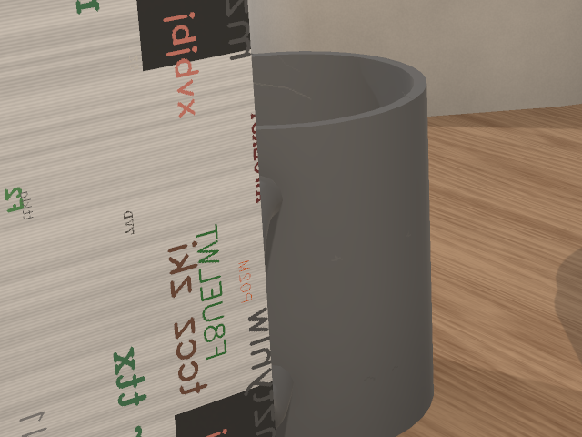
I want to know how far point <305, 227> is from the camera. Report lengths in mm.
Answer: 320 millimeters
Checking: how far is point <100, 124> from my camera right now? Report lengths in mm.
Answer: 186 millimeters
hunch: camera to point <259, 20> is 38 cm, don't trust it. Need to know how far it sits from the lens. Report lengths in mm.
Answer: 594 millimeters
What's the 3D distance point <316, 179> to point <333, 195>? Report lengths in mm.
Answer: 5 millimeters
